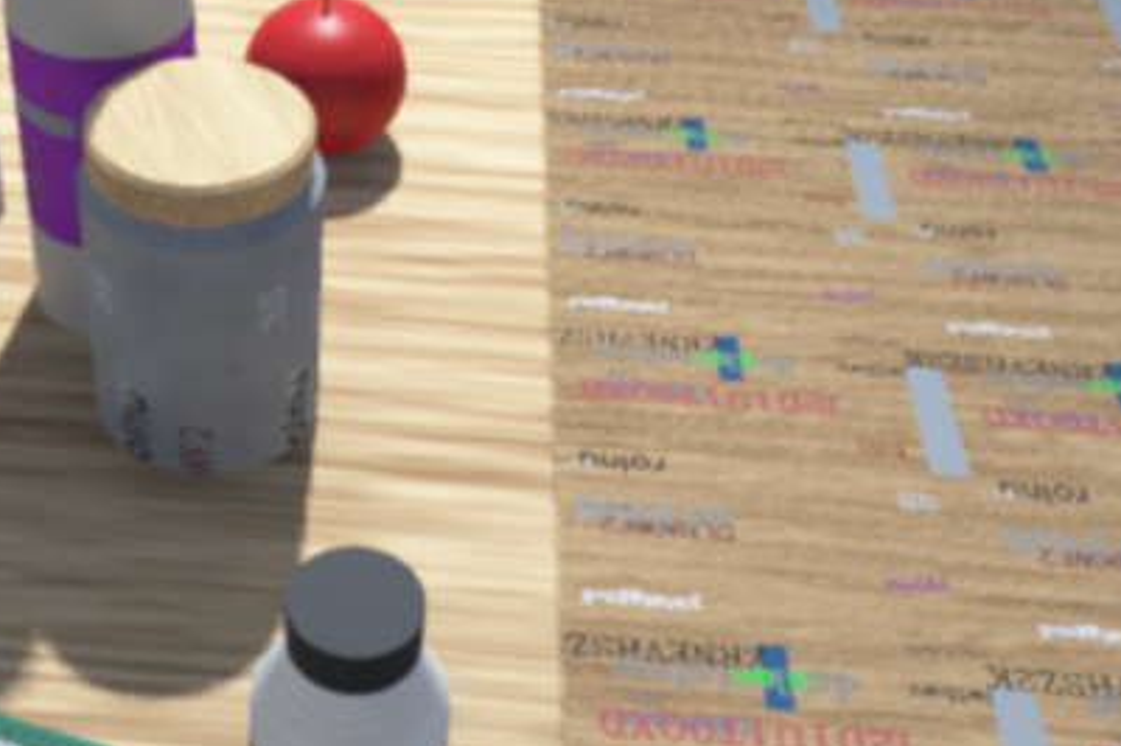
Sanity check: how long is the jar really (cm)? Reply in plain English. Around 12.7 centimeters, longest side.
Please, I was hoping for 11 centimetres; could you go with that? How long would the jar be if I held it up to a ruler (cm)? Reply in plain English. 12.7 centimeters or so.
